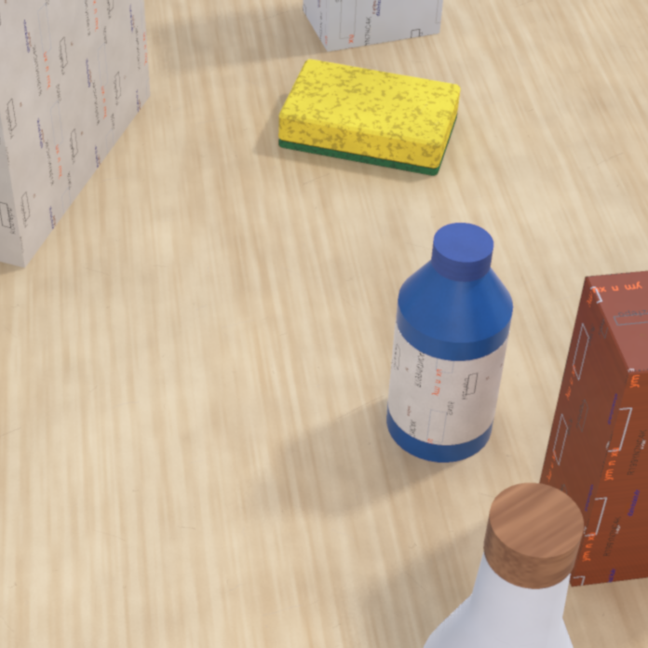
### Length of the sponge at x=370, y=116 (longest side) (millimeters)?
approximately 115 mm

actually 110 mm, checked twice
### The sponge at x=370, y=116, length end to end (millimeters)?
110 mm

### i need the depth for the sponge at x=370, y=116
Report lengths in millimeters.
approximately 897 mm

